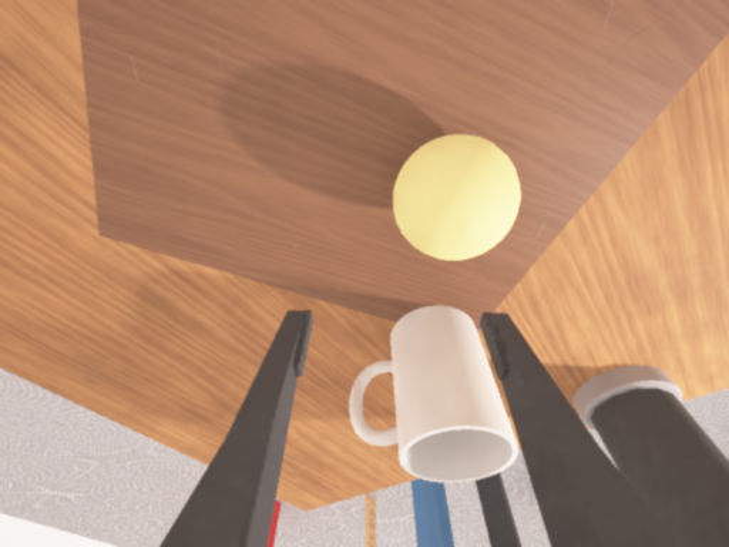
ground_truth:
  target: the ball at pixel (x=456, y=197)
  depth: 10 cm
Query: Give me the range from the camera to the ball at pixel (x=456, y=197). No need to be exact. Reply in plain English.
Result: The stated value is 10 cm.
